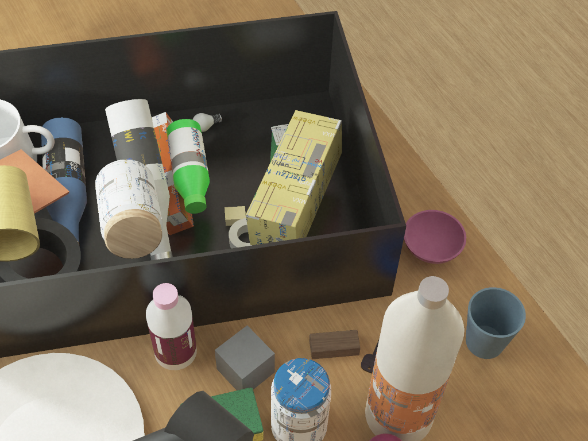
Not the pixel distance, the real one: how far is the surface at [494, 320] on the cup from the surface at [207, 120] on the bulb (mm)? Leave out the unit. 534
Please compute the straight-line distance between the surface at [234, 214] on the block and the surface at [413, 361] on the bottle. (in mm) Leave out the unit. 454
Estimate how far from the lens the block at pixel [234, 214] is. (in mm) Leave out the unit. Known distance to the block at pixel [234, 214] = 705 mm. 705
